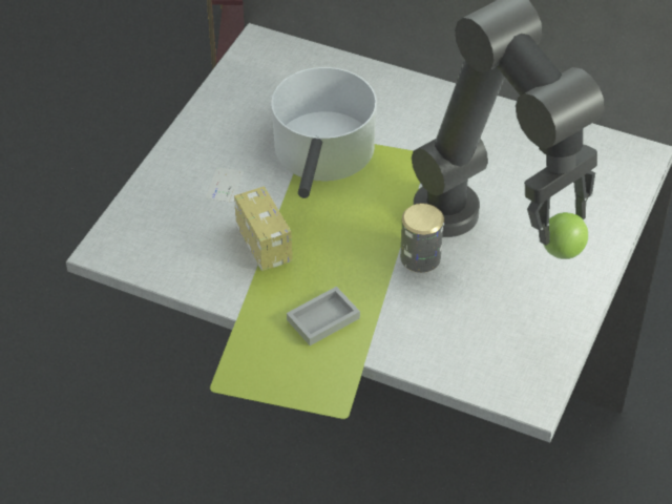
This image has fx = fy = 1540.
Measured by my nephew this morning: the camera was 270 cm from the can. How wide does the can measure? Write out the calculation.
Distance from the camera = 270.0 cm (from the question)
Edge pixels: (401, 236), (441, 239)
Size in the image = sqrt((441 - 401)^2 + (239 - 236)^2) = 40 px
Real size = distance from the camera * size in the image / focal length = 270.0 * 40 / 1540 = 7.0 cm
